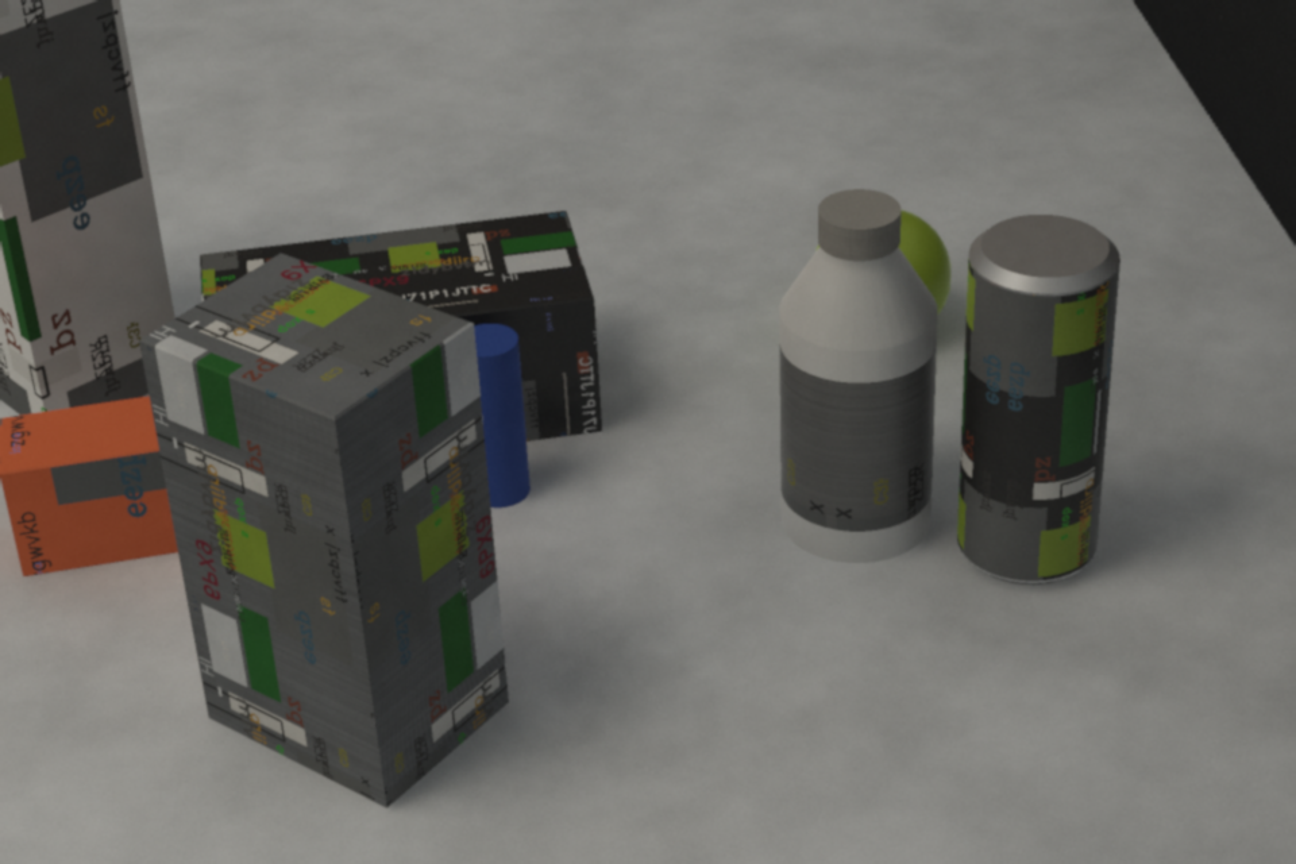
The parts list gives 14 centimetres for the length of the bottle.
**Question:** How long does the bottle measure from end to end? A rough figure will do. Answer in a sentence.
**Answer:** The overall length of the bottle works out to 14 centimetres.

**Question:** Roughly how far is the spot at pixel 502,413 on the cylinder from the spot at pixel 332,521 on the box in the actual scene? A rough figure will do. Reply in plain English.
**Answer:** Straight-line distance, the spot at pixel 502,413 on the cylinder to the spot at pixel 332,521 on the box: 18 centimetres.

